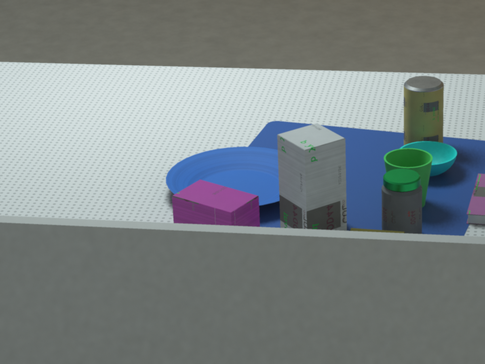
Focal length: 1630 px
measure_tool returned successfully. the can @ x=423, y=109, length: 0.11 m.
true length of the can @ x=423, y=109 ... 0.11 m
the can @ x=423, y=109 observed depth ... 2.74 m
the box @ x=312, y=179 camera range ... 2.38 m
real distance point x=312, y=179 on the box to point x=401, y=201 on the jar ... 0.16 m
